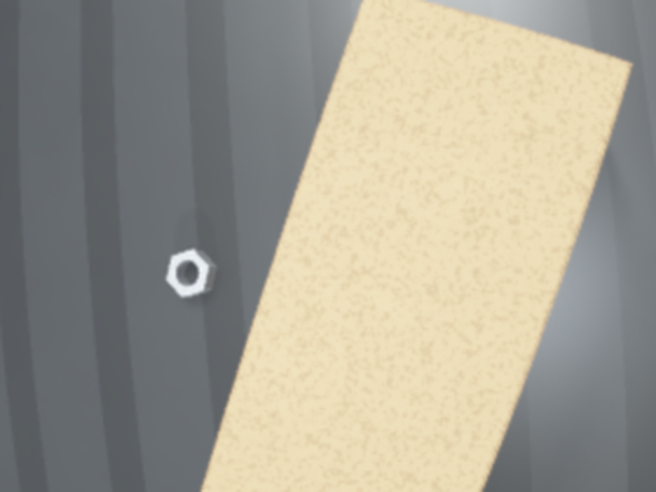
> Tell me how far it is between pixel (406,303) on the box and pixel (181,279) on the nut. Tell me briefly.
Straight line: 5.4 inches.
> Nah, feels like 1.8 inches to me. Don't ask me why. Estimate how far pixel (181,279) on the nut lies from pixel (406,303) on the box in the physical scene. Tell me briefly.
Close to 5.4 inches.
